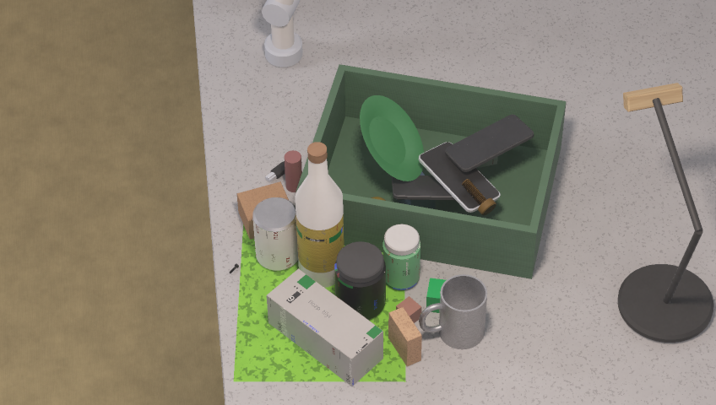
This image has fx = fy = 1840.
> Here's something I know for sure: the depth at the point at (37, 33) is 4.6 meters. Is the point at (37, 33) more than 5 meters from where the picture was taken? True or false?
false
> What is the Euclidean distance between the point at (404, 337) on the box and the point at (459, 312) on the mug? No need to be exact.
0.1 meters
